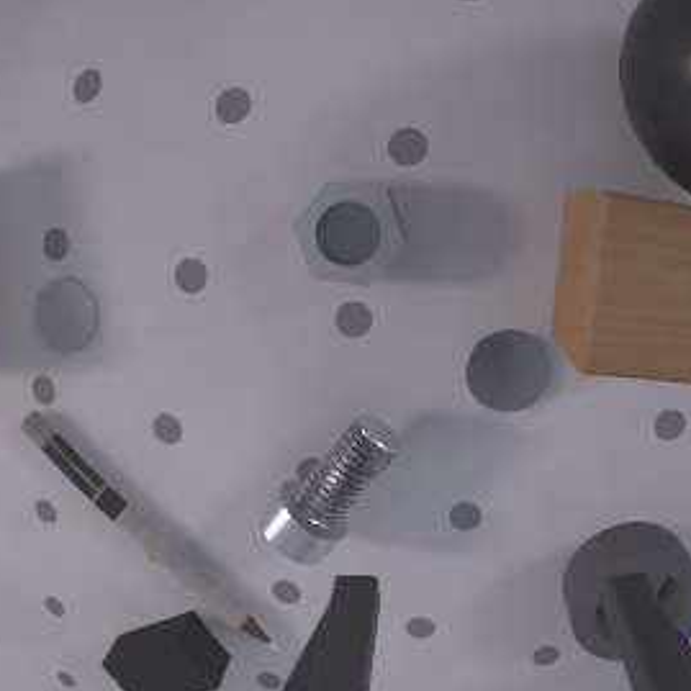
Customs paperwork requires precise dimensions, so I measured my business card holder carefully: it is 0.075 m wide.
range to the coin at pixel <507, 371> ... 0.16 m
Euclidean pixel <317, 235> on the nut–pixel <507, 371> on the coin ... 0.07 m
